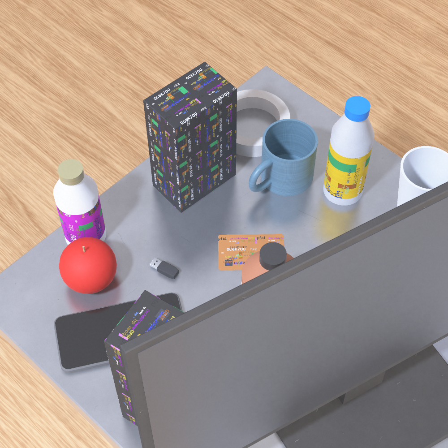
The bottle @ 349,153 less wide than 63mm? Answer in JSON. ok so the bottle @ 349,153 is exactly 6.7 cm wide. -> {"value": false}
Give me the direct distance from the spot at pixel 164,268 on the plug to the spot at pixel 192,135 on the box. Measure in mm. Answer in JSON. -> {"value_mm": 227}
